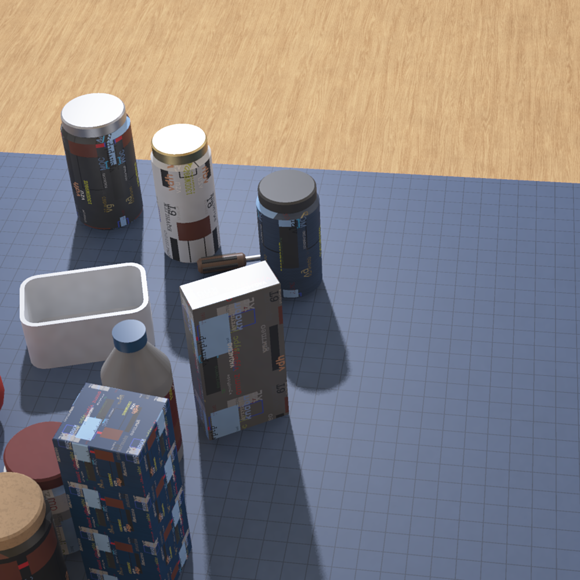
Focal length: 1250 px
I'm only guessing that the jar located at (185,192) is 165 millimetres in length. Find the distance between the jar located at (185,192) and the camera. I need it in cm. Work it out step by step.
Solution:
True size ~ 16.0 cm
Opposite edges: (177, 124), (192, 263)
Apparent size = sqrt((192 - 177)**2 + (263 - 124)**2) = 140 px
Distance = focal length * true size / apparent size = 1250 * 16.0 / 140 = 142.9 cm
